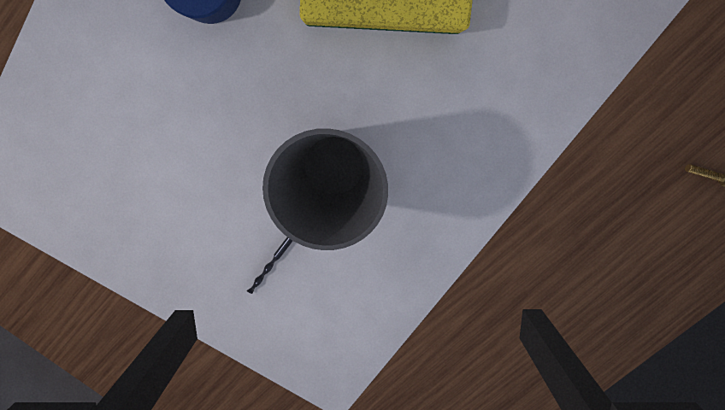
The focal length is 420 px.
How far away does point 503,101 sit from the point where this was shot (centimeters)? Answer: roughly 30.1 centimetres
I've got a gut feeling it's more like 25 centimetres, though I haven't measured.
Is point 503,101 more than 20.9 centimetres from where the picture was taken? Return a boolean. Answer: true
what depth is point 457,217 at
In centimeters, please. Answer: roughly 32.5 centimetres
